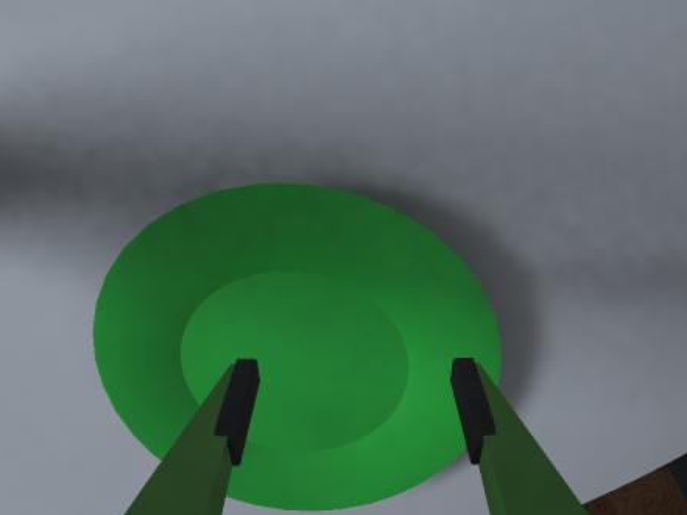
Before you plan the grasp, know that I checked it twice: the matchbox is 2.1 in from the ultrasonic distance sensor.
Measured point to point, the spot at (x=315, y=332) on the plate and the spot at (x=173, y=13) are 5.7 in apart.
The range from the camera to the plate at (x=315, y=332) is 8.7 in.
